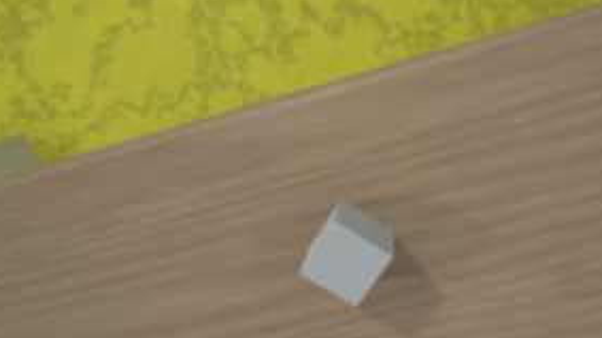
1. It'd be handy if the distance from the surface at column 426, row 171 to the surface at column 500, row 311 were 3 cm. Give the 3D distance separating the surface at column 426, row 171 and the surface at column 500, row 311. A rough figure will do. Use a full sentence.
Measured point to point, the surface at column 426, row 171 and the surface at column 500, row 311 are 6 cm apart.
